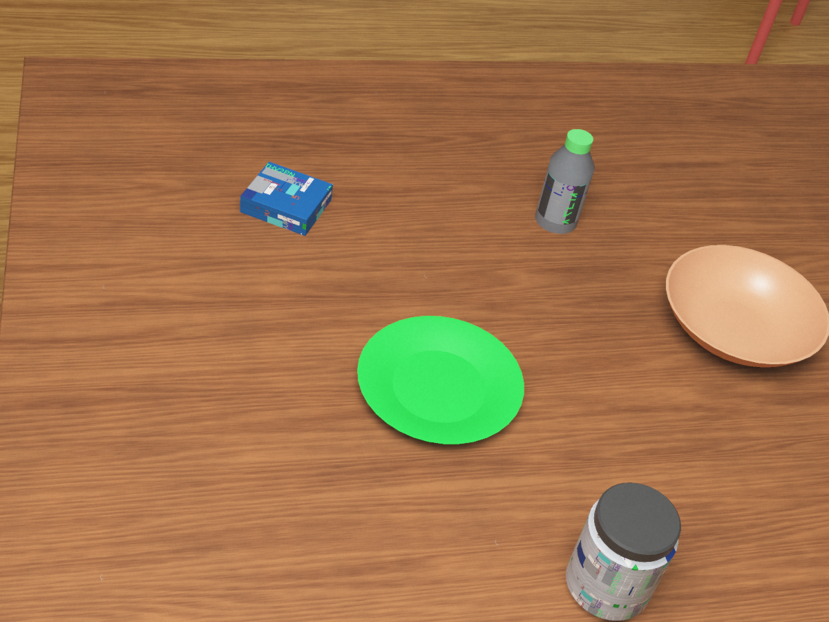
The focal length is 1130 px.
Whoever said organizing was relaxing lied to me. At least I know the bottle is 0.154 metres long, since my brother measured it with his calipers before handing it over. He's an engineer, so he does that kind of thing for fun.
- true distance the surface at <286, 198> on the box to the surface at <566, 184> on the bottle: 0.381 metres
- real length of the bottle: 0.154 metres
